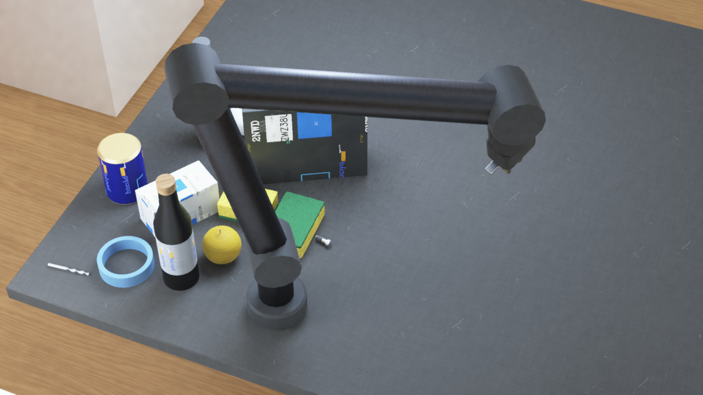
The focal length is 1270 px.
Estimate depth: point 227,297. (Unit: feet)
6.8
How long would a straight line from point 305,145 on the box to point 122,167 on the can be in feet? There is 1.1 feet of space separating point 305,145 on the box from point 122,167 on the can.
1.1
